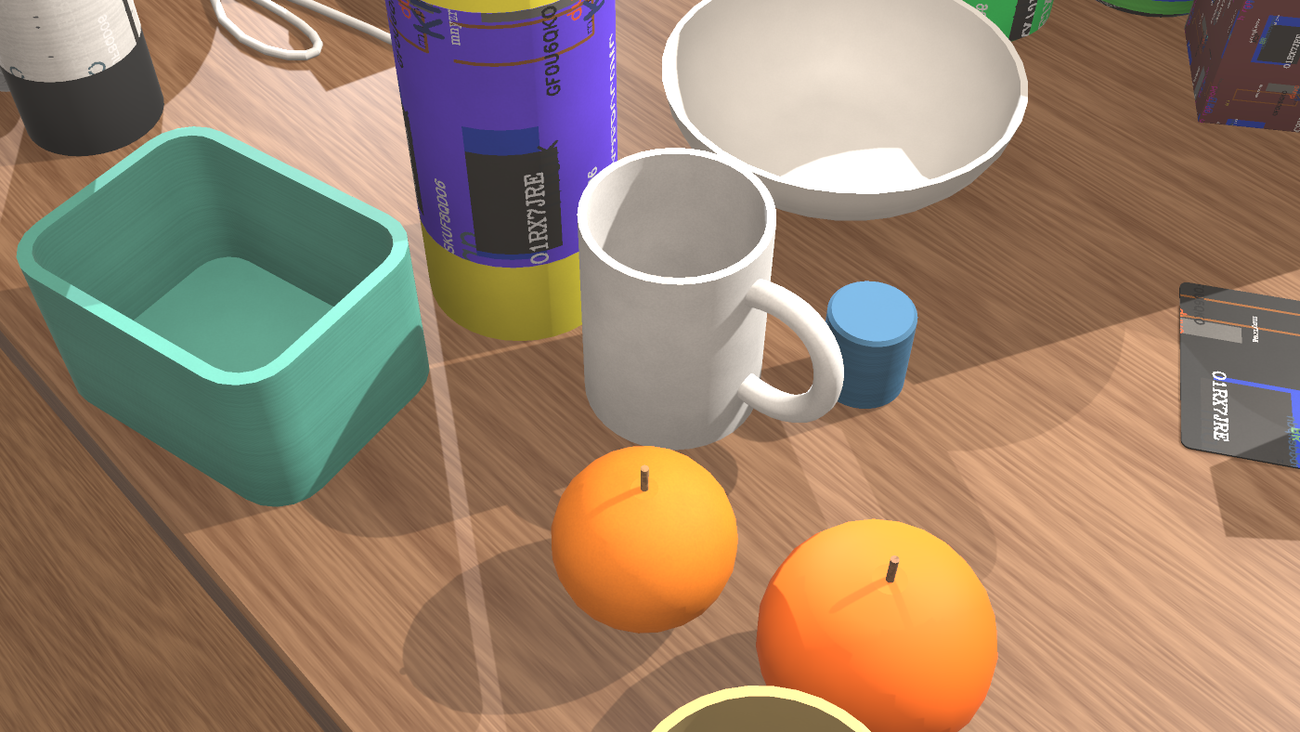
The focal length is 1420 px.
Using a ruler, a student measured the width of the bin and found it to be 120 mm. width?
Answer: It's 120 mm.
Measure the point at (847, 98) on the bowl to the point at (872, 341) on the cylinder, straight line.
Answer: It comes to 157 mm.
